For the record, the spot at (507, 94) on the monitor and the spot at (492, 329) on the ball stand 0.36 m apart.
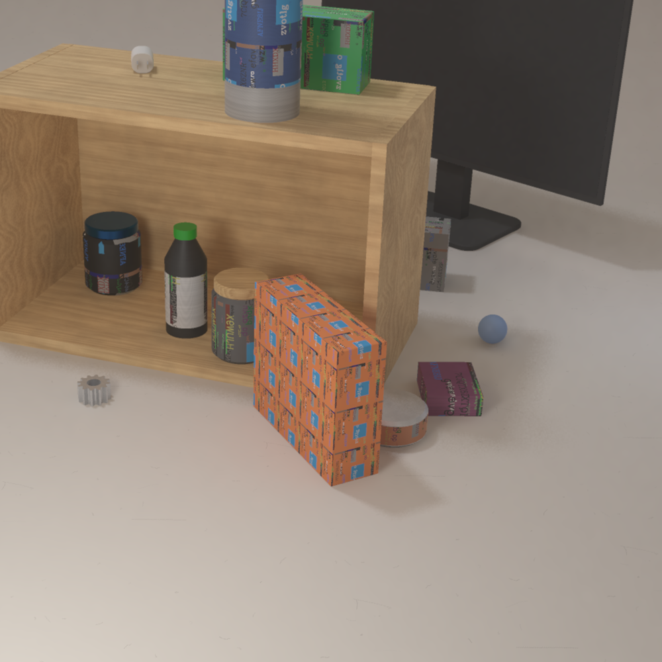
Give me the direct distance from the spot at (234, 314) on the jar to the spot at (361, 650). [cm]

42.6

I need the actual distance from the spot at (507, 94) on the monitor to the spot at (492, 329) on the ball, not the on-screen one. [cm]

36

